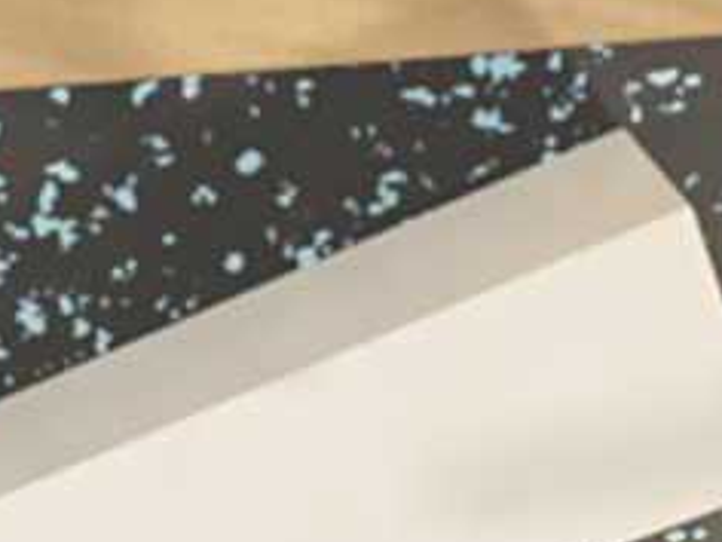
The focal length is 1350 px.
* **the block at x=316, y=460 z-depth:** 0.121 m
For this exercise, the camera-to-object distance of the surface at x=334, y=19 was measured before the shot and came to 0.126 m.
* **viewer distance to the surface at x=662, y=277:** 0.117 m
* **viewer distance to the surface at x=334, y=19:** 0.126 m
